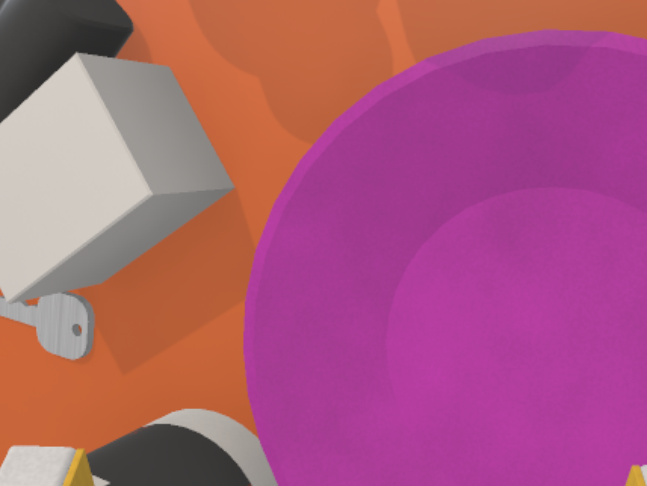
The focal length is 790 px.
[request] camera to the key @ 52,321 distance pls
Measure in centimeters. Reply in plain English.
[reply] Approximately 25.7 cm.
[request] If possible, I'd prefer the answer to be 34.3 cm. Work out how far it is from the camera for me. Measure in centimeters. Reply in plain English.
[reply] Roughly 25.7 cm from the viewpoint.
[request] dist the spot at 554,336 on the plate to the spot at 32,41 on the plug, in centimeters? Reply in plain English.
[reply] ~15.1 cm
